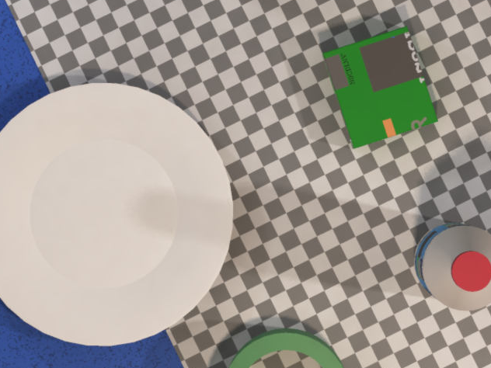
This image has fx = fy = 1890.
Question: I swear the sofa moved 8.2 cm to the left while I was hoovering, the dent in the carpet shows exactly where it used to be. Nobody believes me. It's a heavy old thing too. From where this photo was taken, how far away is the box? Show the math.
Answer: Physical span ≈ 7.4 cm
Opposite edges: (337, 101), (422, 73)
Apparent span = √((422 − 337)² + (101 − 73)²) = 89 px
Distance = focal length × physical span / apparent span = 1890 × 7.4 / 89 = 157.1 cm
